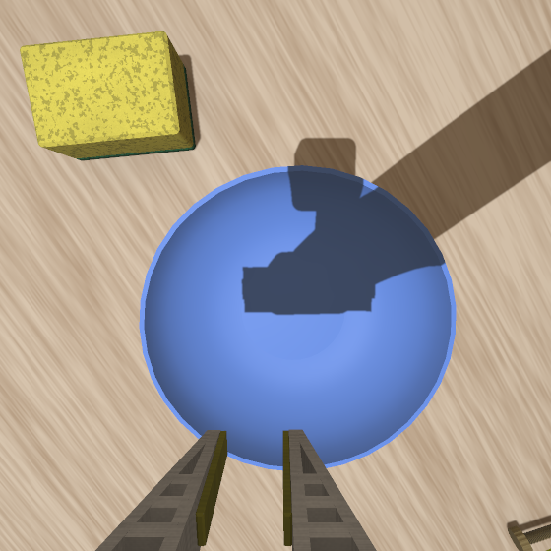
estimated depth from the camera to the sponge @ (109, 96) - 18 centimetres
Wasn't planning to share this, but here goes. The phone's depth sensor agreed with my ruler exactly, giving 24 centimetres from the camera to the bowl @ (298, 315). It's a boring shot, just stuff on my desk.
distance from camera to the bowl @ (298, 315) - 24 centimetres
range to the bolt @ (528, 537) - 26 centimetres
